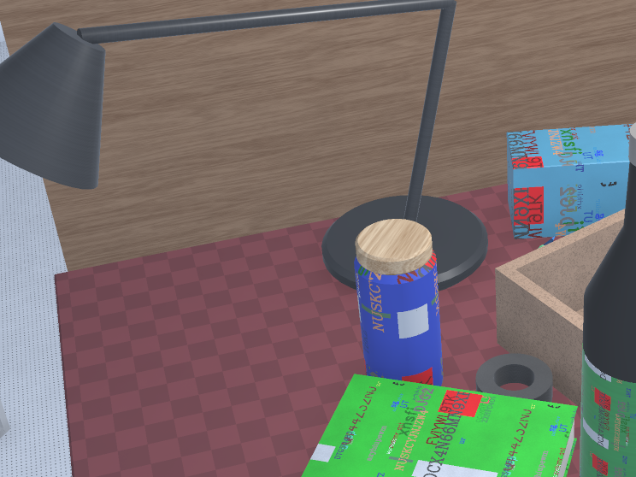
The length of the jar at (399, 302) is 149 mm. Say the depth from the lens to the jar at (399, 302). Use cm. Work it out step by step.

True span ≈ 14.9 cm, as given
Opposite edges: (392, 219), (402, 379)
Span in the image = √((402 - 392)² + (379 - 219)²) = 160 px
Focal length ≈ 1260 px
Distance = focal length · true span / span in the image = 1260 · 14.9 / 160 = 117.3 cm
